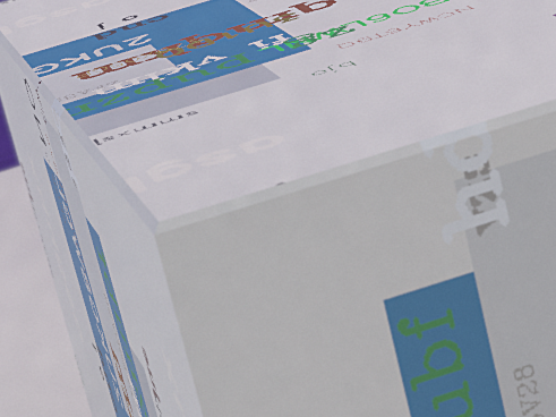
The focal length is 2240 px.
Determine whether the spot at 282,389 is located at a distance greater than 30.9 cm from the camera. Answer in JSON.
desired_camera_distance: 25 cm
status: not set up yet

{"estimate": false}

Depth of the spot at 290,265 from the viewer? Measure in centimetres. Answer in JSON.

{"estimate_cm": 19.8}

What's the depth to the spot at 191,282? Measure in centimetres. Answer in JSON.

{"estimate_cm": 19.6}

